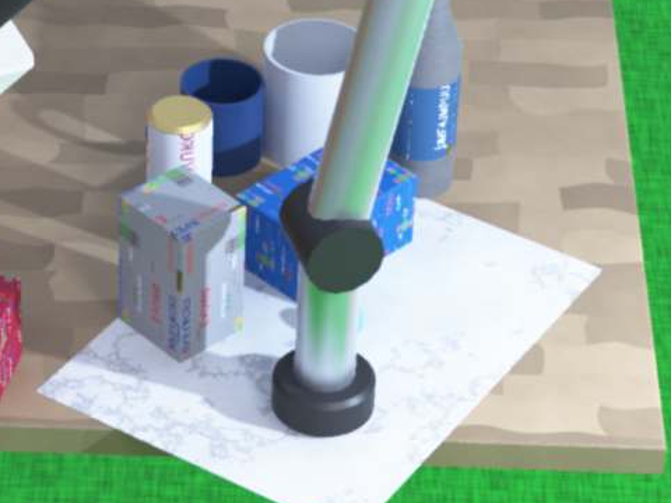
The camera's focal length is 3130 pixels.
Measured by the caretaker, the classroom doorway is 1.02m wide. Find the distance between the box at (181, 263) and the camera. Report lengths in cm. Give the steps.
Real span ≈ 15.6 cm
Opposite edges: (182, 165), (182, 361)
Apparent span = 361 − 165 = 196 px
Distance = focal length × real span ÷ apparent span = 3130 × 15.6 ÷ 196 = 249.1 cm
